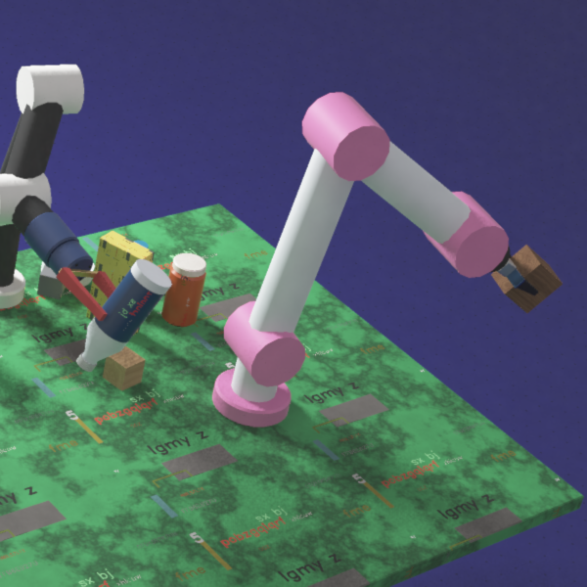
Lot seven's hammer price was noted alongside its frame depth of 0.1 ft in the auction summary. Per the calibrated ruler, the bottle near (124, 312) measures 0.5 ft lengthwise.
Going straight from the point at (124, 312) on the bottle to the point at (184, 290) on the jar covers 1.3 ft.
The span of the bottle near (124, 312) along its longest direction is 0.5 ft.
